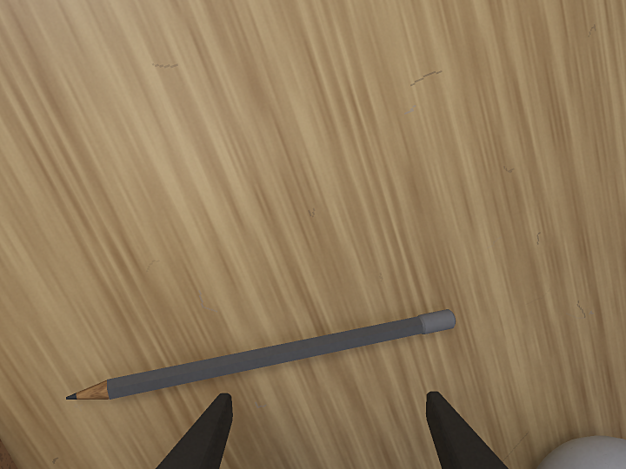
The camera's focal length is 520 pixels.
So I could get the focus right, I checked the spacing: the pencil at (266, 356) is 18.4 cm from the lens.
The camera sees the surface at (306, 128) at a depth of 17.4 cm.
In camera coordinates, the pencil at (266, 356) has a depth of 18.4 cm.
